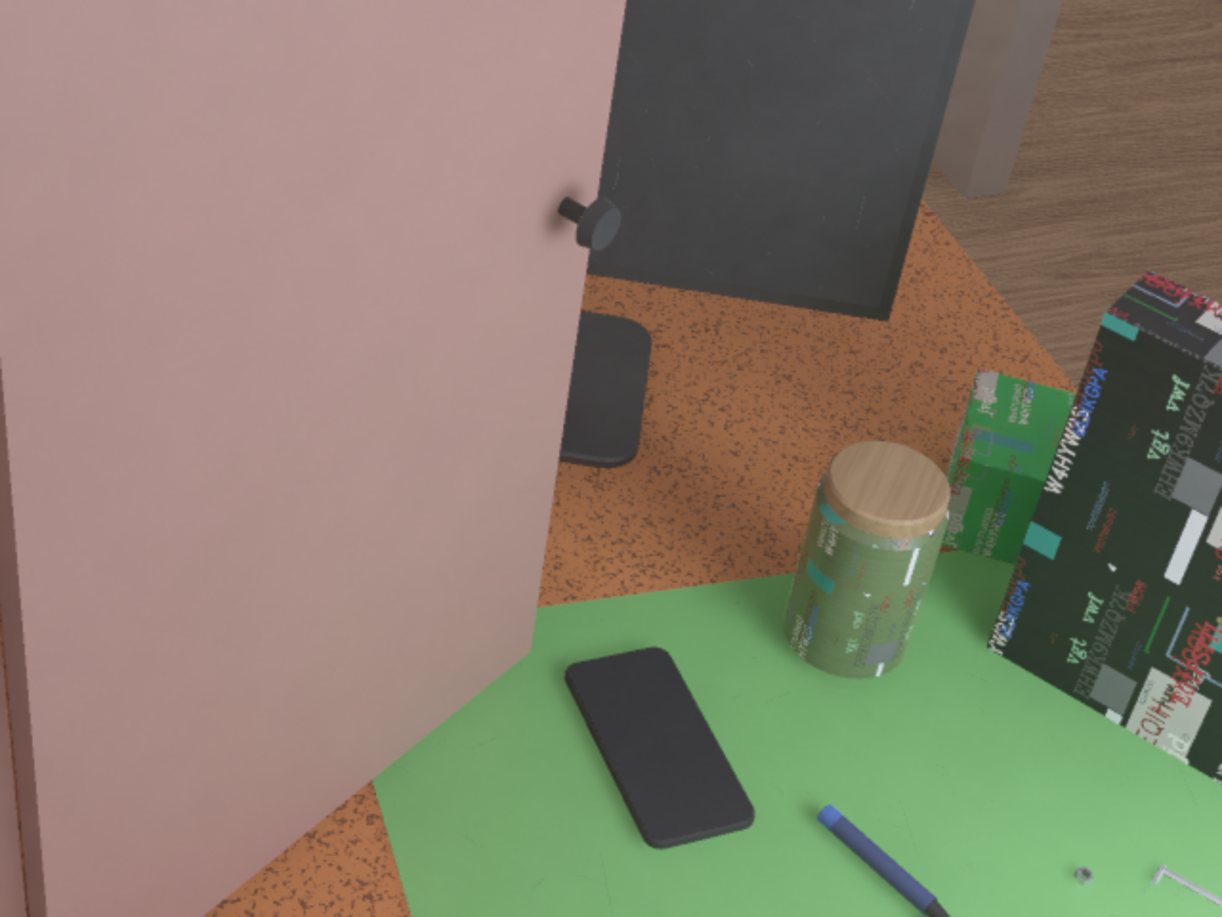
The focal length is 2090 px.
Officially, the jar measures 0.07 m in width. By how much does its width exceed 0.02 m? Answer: 0.05 m
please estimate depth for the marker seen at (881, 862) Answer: 1.07 m
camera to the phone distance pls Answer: 1.11 m
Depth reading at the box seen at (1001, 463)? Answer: 1.23 m
